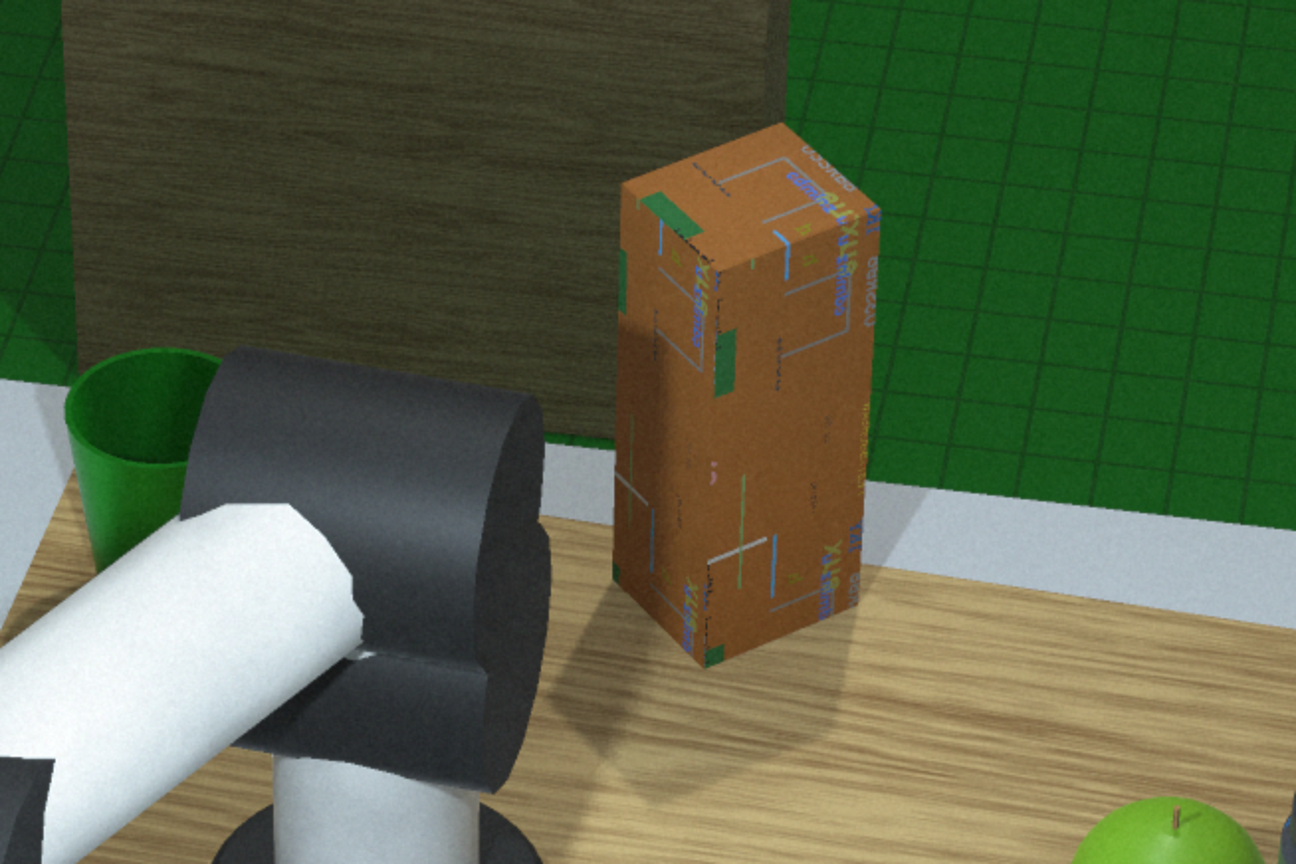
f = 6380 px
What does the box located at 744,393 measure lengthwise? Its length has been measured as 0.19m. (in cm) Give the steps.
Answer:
Actual size = 19.0 cm (your figure)
No estimate is needed, so the answer is 19.0 cm.
